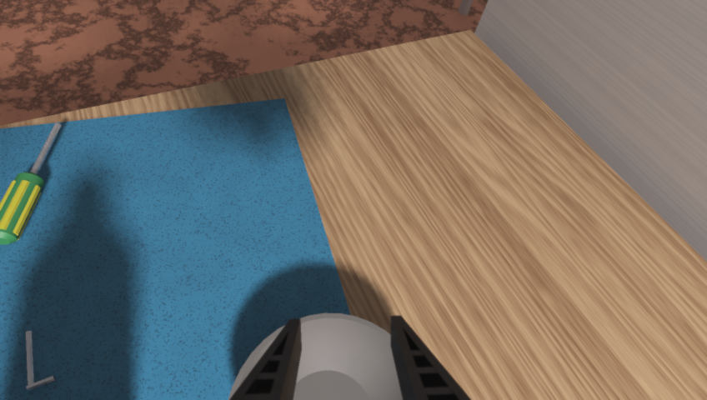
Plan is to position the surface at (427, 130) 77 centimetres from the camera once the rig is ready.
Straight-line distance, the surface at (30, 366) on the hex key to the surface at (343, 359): 18 centimetres.
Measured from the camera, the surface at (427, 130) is 39 centimetres away.
